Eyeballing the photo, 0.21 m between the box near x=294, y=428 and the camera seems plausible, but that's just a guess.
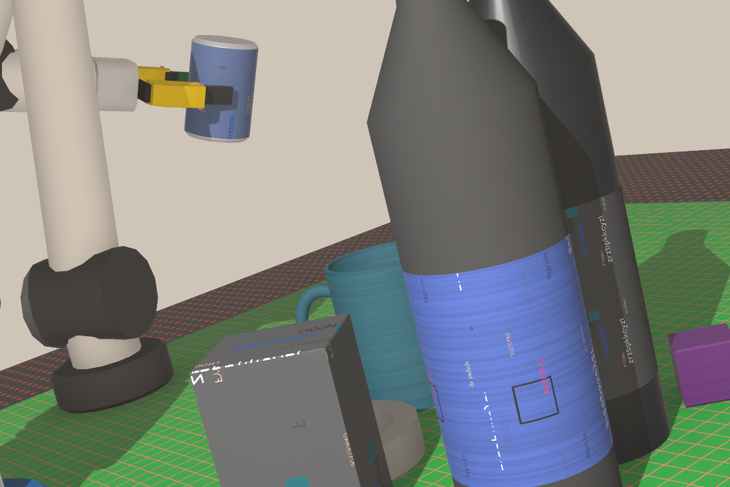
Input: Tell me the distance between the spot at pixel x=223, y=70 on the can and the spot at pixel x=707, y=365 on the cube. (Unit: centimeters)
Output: Roughly 73.1 cm.
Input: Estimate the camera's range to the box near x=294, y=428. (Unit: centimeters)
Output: Roughly 66.7 cm.
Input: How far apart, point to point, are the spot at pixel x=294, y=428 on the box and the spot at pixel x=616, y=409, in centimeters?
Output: Roughly 18.7 cm.
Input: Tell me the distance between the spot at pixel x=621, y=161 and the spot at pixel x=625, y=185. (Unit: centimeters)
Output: Roughly 71.3 cm.
